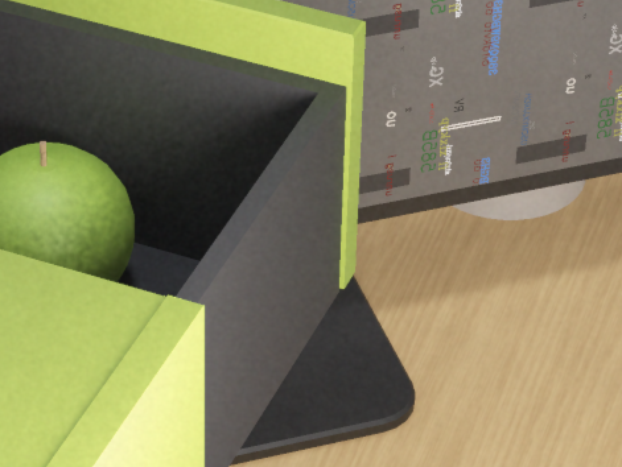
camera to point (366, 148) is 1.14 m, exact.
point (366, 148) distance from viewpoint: 1.14 m
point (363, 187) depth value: 1.15 m
